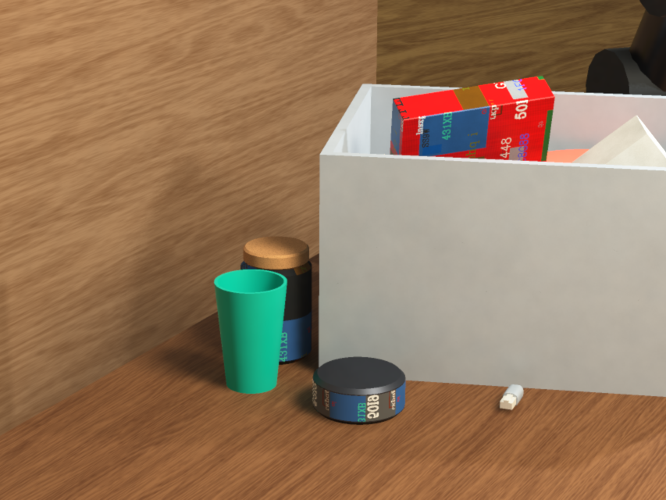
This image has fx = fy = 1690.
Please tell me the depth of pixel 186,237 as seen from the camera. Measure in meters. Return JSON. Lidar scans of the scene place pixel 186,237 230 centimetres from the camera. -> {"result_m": 2.3}
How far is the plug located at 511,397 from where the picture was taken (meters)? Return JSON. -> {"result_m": 1.55}
